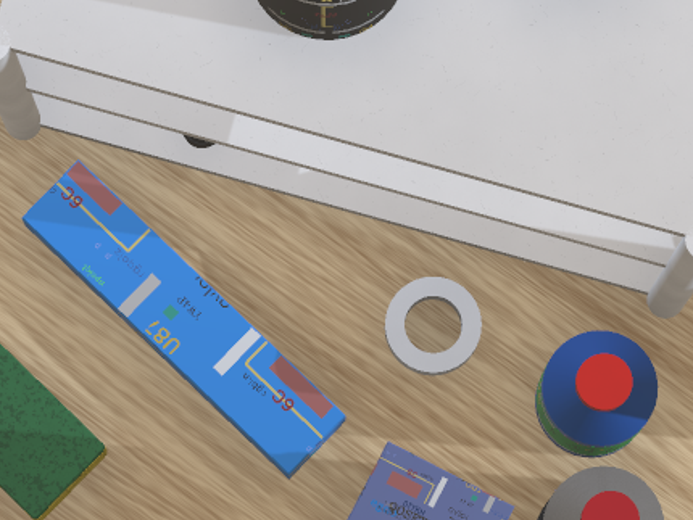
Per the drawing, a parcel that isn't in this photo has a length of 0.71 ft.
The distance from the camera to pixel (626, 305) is 8.8 ft.
